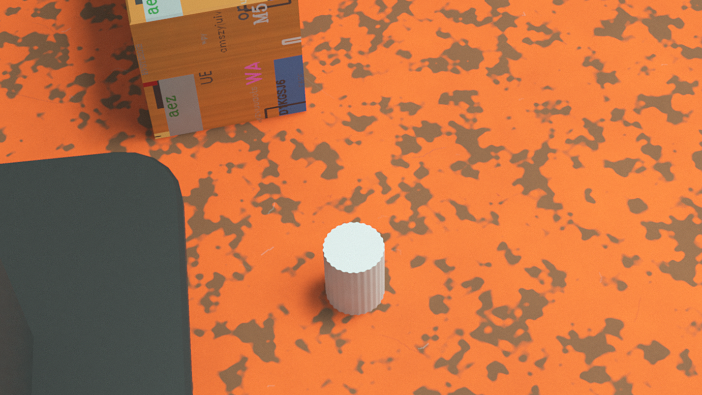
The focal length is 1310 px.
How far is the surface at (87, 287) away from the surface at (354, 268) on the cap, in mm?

99

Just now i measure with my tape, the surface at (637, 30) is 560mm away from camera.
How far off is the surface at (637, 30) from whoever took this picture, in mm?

560

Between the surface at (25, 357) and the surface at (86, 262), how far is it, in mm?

49

